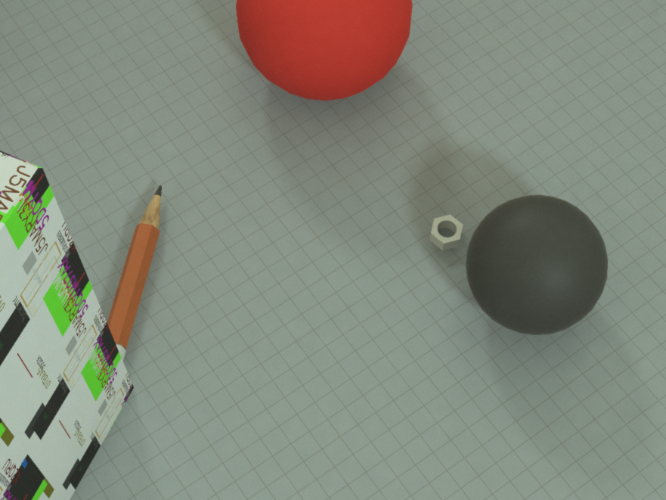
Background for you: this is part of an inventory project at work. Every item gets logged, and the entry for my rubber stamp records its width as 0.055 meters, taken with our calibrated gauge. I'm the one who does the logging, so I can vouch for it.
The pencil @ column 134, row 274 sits 0.477 meters from the camera.
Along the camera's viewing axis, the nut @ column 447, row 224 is 0.497 meters out.
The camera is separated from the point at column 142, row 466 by 0.45 meters.
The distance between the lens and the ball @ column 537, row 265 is 0.432 meters.
